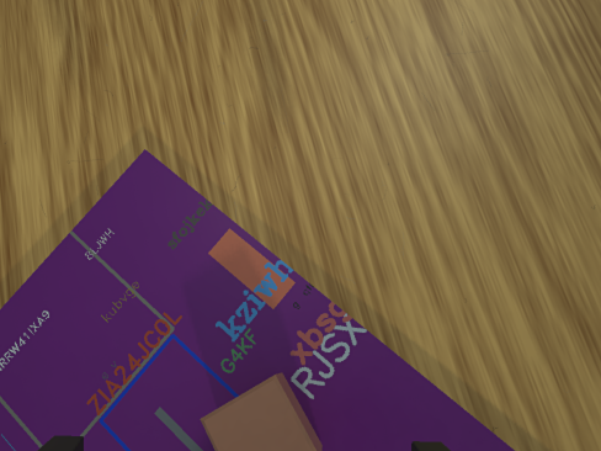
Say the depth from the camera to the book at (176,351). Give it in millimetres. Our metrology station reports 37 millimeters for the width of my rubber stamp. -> About 219 millimeters.
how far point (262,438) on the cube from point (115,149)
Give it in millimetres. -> About 159 millimeters.
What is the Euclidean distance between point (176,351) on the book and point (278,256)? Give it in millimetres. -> About 62 millimeters.
